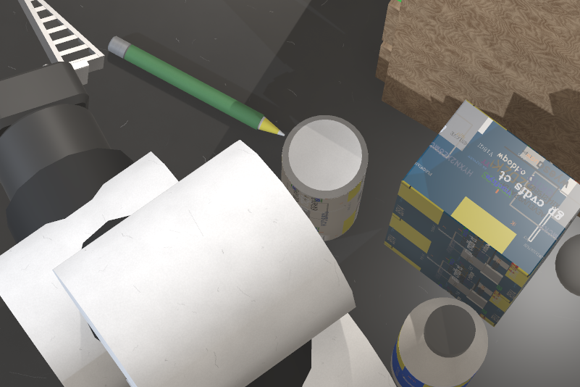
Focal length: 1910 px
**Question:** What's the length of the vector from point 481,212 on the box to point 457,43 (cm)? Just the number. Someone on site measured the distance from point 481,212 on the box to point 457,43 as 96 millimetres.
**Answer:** 9.6

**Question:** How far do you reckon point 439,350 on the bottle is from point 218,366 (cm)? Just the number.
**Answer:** 19.8

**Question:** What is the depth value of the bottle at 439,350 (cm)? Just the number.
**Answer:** 107.9

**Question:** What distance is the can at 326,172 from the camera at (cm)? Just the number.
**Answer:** 110.8

